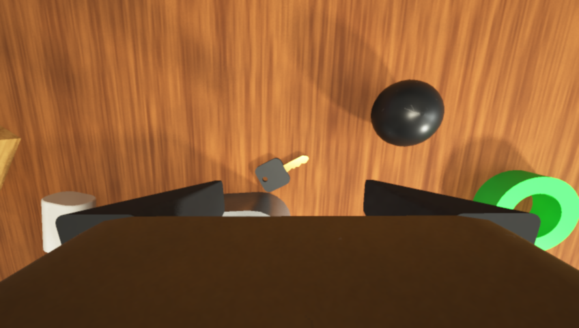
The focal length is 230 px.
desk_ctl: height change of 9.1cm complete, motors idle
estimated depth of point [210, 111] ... 16.4cm
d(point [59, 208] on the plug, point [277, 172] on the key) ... 15.6cm
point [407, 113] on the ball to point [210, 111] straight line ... 12.8cm
